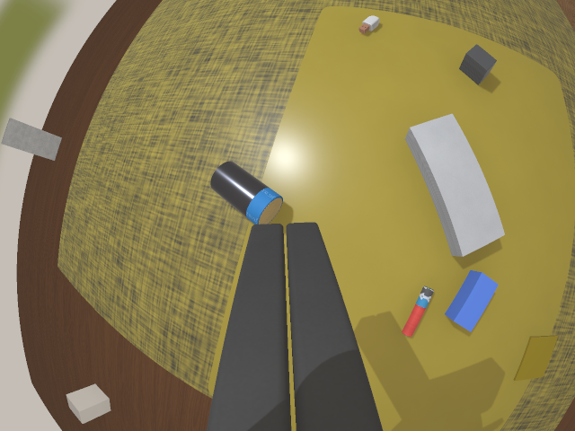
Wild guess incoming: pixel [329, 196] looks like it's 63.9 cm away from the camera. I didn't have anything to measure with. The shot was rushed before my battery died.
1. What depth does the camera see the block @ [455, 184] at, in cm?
16 cm.
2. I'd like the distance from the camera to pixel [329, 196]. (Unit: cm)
21.1 cm.
